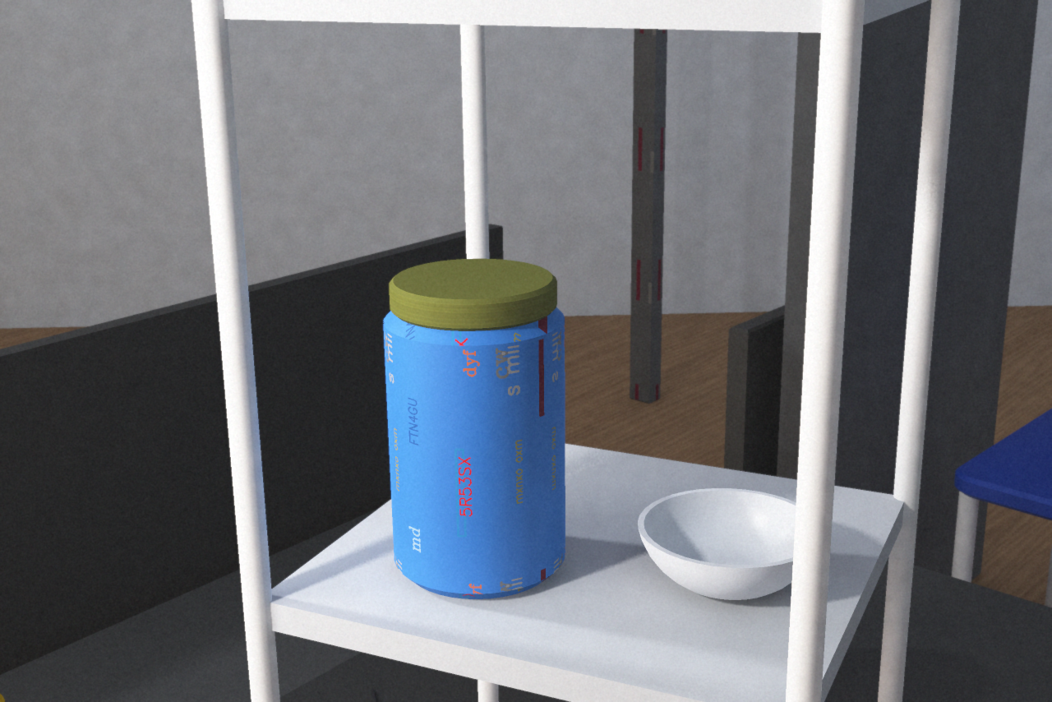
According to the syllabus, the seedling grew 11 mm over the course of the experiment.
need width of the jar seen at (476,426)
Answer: 83 mm.
